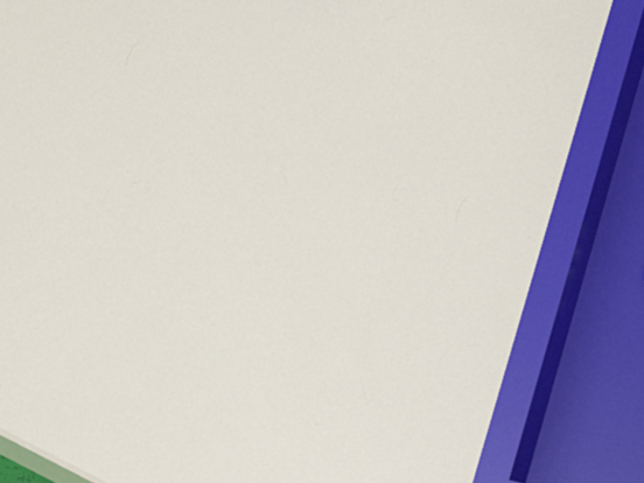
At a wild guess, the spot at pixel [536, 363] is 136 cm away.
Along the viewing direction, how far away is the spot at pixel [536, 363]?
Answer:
122 cm
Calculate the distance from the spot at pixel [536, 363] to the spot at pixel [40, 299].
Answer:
22 cm
